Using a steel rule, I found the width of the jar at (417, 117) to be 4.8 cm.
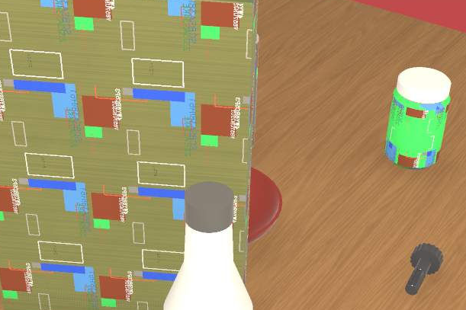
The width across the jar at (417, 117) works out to 4.8 cm.
